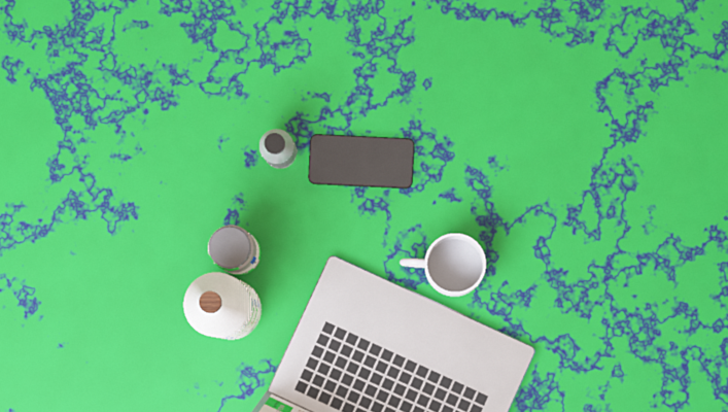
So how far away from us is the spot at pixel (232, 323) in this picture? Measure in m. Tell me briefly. Roughly 2.89 m from the viewpoint.
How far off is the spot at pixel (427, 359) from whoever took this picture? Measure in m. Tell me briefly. 3.11 m, roughly.
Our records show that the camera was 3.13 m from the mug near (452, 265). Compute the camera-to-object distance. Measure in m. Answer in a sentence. That's given as 3.13 m.
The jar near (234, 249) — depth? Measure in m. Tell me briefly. 2.99 m from the camera.
